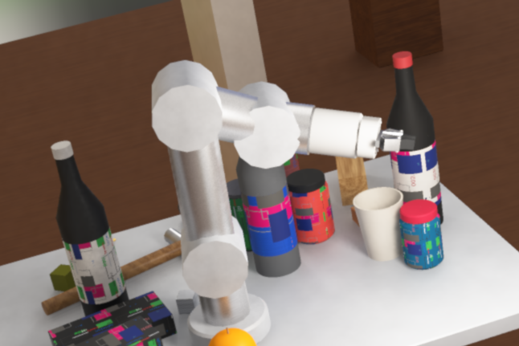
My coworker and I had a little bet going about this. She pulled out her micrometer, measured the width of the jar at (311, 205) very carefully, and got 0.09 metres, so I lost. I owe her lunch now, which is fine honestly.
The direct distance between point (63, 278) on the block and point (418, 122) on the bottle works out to 0.88 metres.
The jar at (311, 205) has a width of 0.09 metres.
